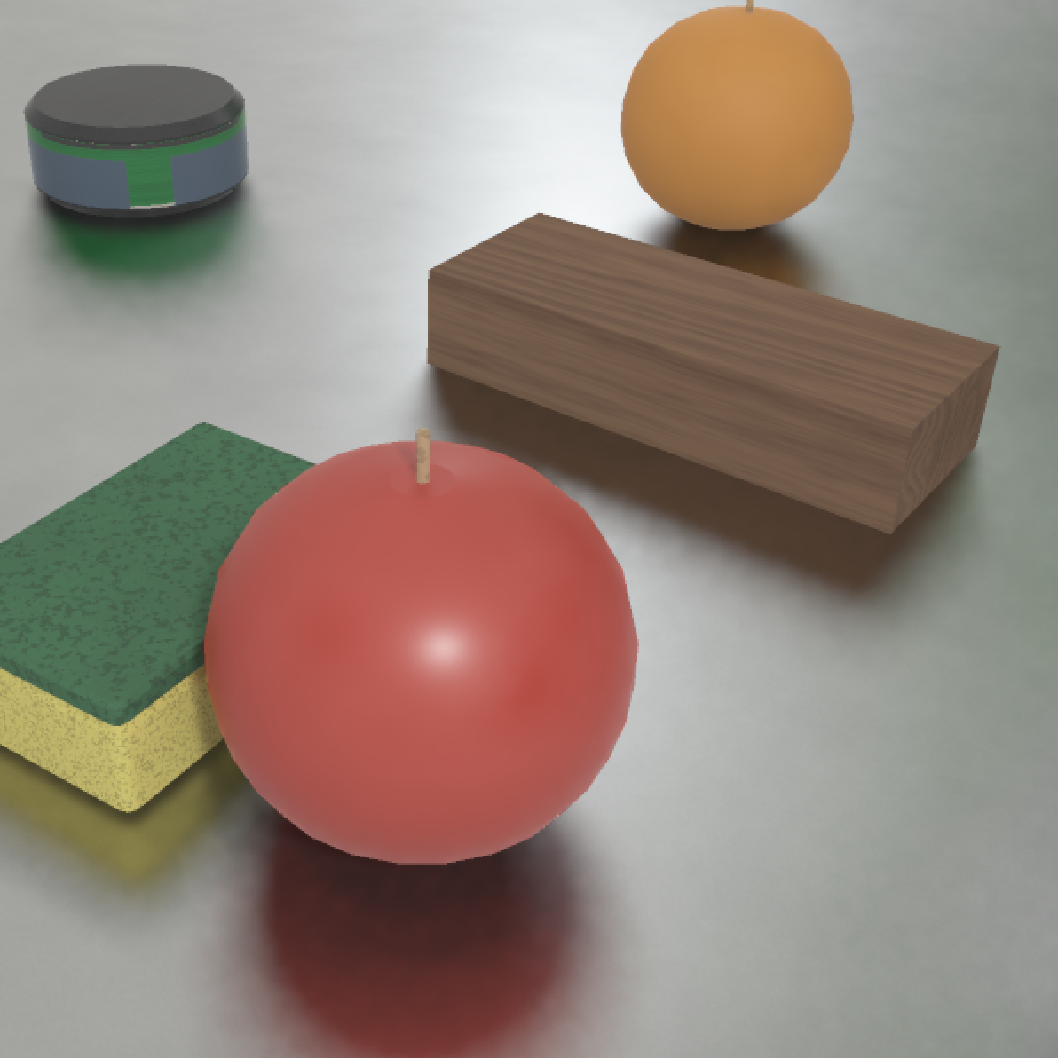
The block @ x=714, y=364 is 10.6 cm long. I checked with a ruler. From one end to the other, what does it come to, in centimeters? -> 10.6 centimeters
